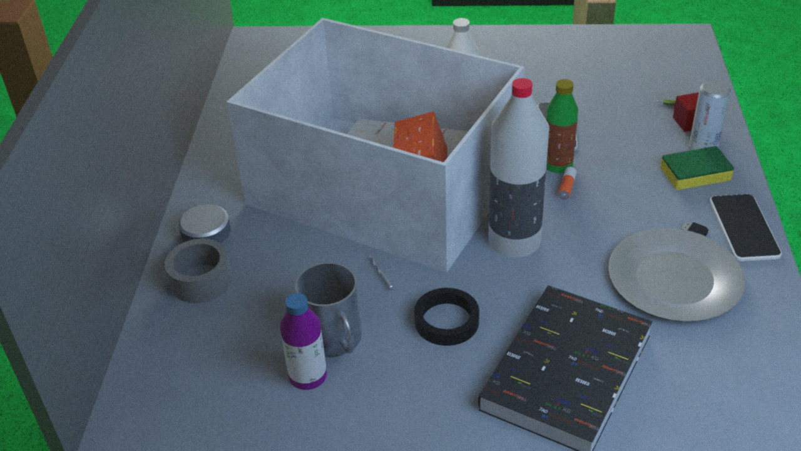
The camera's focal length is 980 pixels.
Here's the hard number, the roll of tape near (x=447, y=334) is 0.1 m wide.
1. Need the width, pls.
0.1 m.
